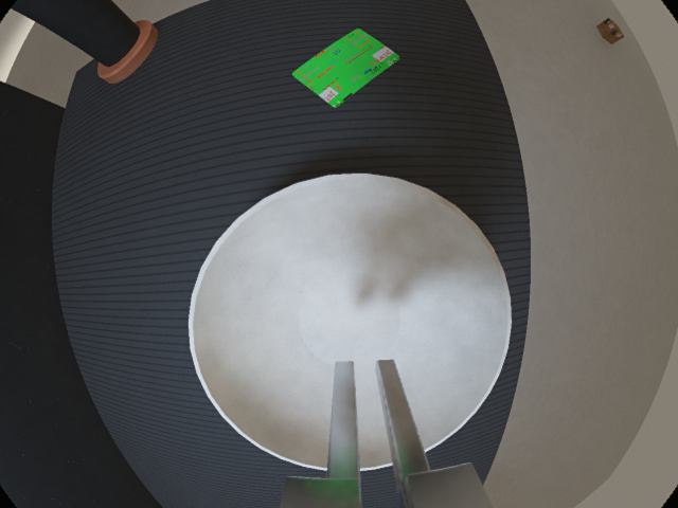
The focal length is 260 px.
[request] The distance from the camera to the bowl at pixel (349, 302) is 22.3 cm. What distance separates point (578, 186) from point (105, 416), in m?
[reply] 2.044
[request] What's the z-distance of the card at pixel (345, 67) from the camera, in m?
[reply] 0.209
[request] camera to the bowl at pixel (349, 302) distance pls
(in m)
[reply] 0.223
